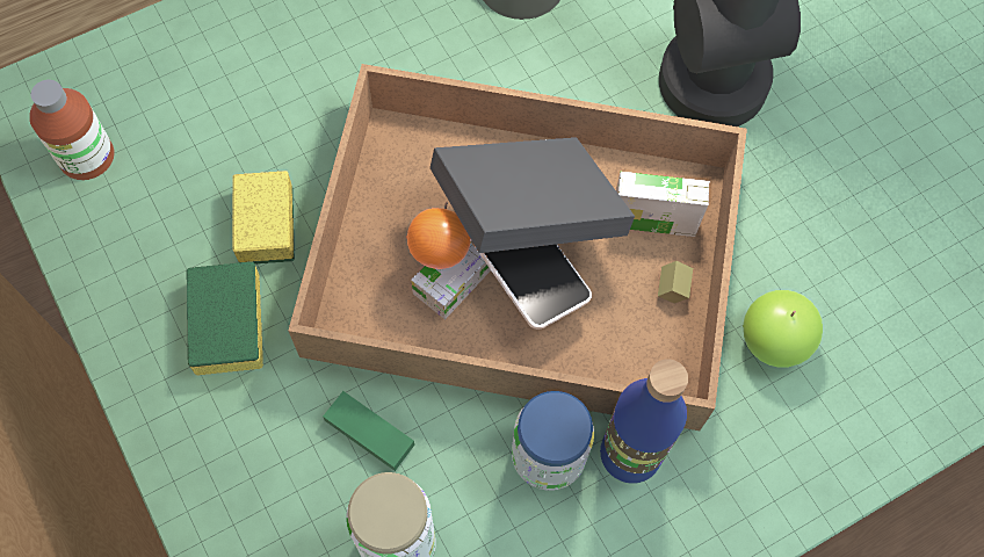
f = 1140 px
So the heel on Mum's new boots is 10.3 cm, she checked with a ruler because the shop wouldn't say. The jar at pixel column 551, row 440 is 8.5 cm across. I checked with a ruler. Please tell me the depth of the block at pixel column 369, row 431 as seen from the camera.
That's 136 cm.
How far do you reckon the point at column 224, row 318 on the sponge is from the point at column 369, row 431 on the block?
It comes to 22.6 cm.
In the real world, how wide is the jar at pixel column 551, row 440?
8.5 cm wide.
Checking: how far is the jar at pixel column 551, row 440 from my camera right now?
125.3 cm from the camera.
